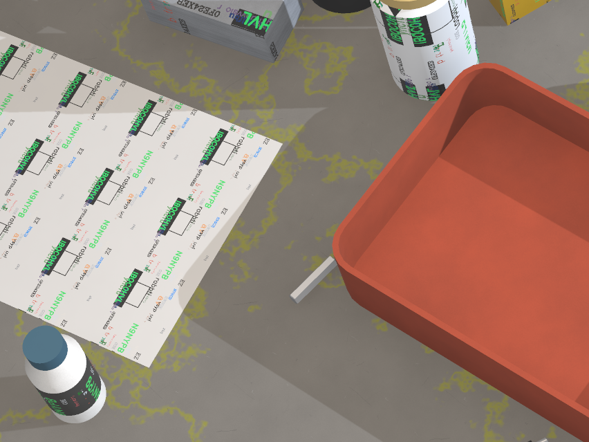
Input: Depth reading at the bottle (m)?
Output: Around 1.73 meters
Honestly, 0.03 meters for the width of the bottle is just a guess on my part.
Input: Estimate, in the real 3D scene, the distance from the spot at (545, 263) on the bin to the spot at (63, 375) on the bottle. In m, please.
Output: Around 0.37 meters
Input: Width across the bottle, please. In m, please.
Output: Around 0.04 meters
